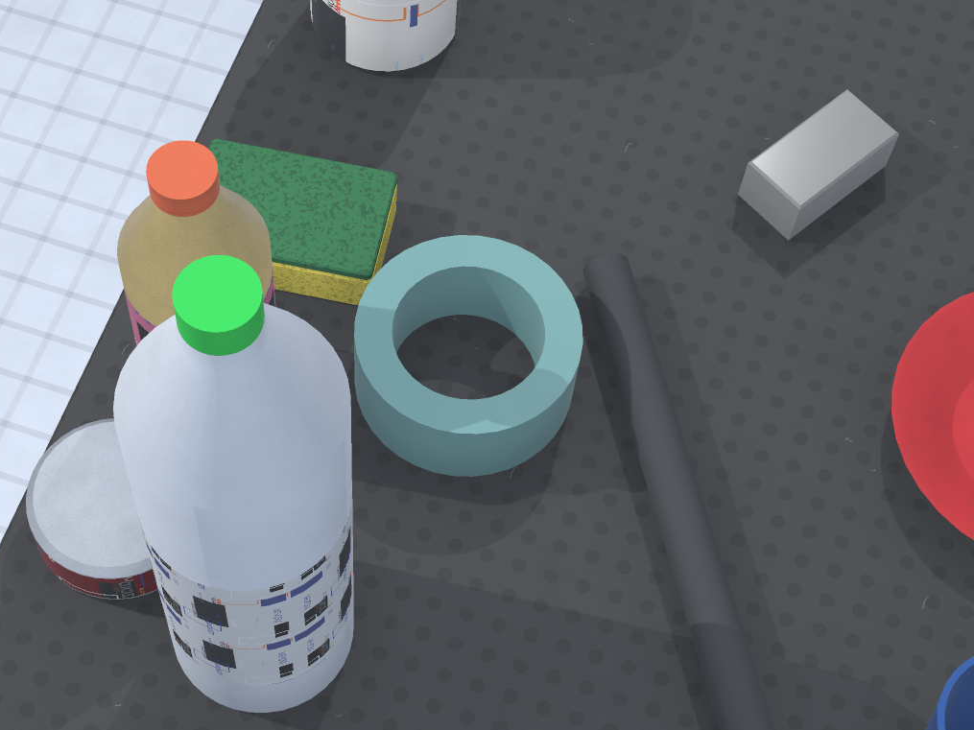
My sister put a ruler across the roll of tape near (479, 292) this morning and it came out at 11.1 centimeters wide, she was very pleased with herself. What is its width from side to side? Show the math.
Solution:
True size ≈ 11.1 cm, as given
There's nothing to calculate: the width is 11.1 cm.
